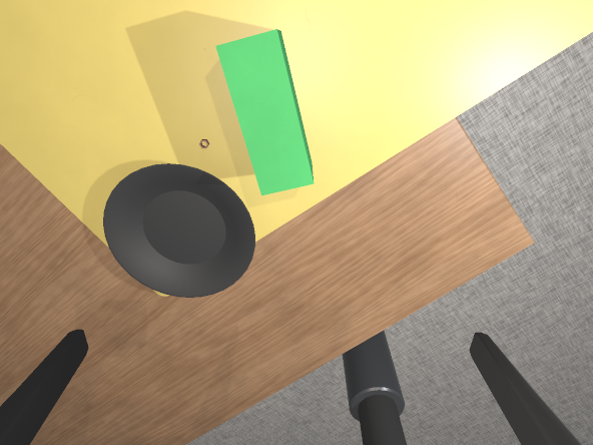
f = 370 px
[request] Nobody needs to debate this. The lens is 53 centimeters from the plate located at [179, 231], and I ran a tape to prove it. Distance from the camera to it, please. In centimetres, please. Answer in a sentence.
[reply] The distance from the camera to the plate located at [179, 231] is 53 centimeters.
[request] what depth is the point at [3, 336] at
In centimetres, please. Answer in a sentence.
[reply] Measured from the camera, the point at [3, 336] is 62.8 centimeters away.
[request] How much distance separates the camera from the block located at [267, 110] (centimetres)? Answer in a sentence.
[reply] The distance from the camera to the block located at [267, 110] is 38 centimeters.
